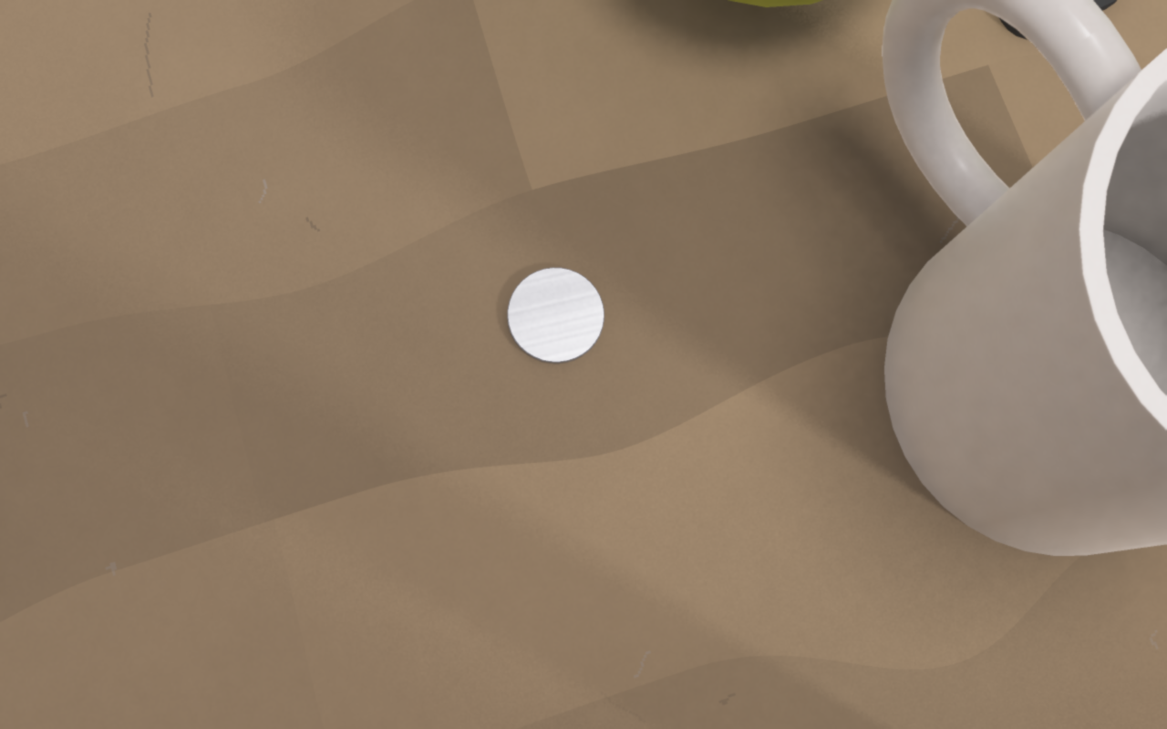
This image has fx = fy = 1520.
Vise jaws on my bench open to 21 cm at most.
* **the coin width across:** 1.8 cm
